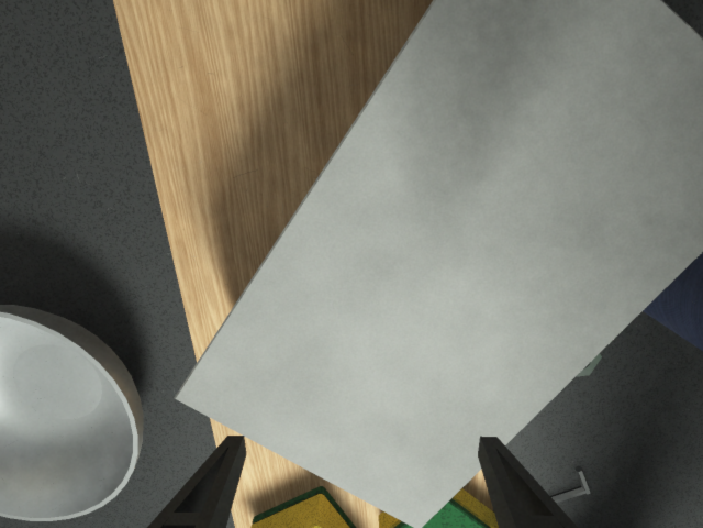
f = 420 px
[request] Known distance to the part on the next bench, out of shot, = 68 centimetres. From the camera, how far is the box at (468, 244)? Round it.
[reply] 16 centimetres
